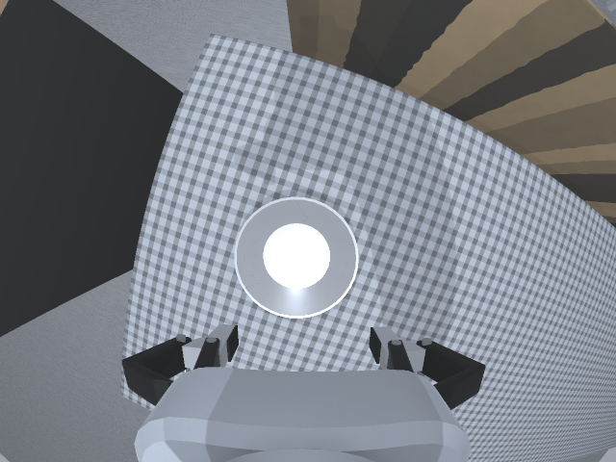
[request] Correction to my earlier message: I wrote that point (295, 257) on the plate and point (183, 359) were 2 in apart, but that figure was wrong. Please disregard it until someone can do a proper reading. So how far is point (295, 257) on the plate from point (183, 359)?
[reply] 9.9 in
